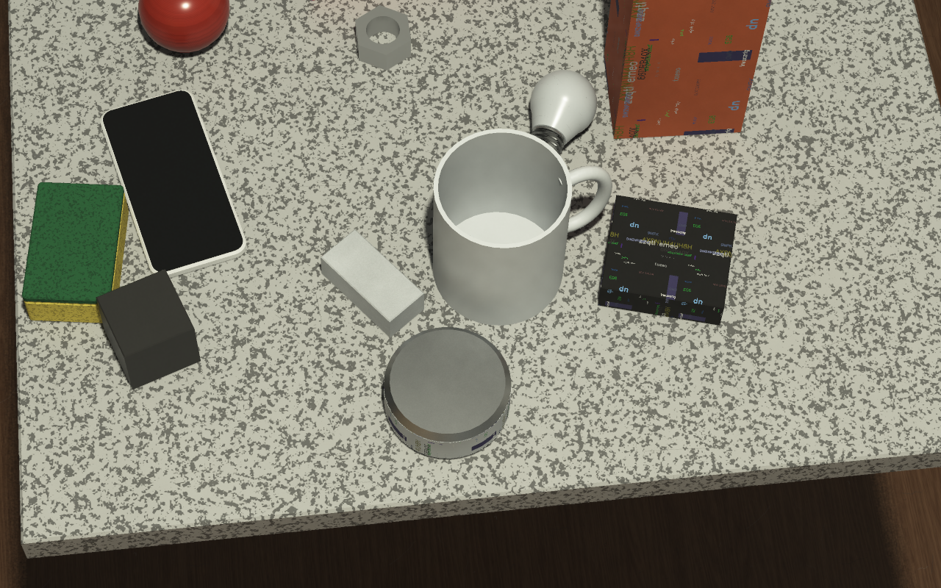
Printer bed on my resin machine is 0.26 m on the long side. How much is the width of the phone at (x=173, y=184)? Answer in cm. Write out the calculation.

Distance from the camera ≈ 159.4 cm
Edge pixels: (126, 199), (219, 167)
Size in pixels = sqrt((219 - 126)^2 + (199 - 167)^2) = 98 px
Focal length ≈ 2250 px
Real size = distance from the camera * size in pixels / focal length = 159.4 * 98 / 2250 = 6.9 cm
